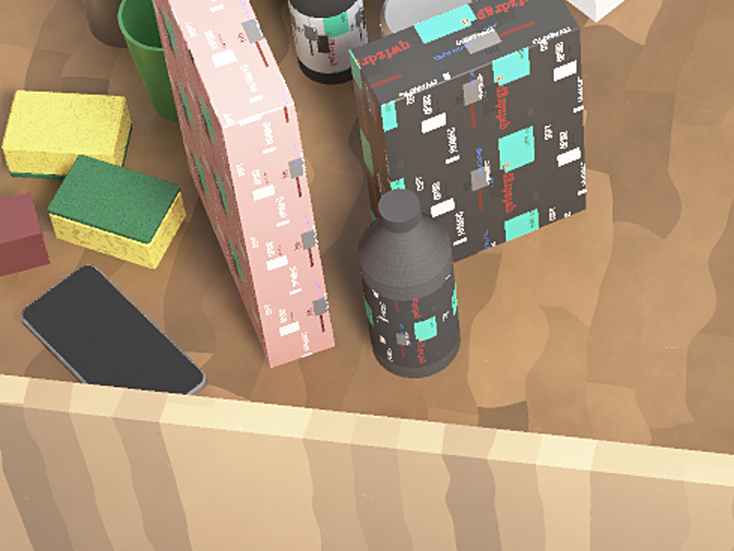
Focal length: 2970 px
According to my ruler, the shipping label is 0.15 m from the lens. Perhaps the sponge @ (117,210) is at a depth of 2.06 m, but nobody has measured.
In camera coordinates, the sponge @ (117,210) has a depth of 2.32 m.
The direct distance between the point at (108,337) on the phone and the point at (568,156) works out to 0.38 m.
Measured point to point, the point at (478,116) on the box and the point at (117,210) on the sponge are 0.32 m apart.
